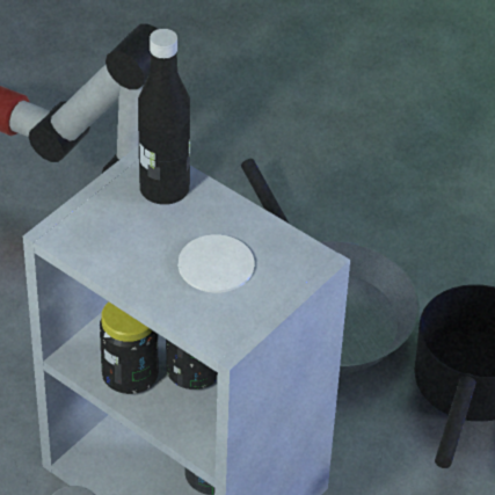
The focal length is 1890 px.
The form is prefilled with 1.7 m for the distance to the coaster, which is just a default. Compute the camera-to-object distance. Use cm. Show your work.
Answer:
Physical size ≈ 8.5 cm
Opposite edges: (179, 263), (253, 263)
Apparent size = 253 - 179 = 74 px
Depth = focal length * physical size / apparent size = 1890 * 8.5 / 74 = 217.1 cm
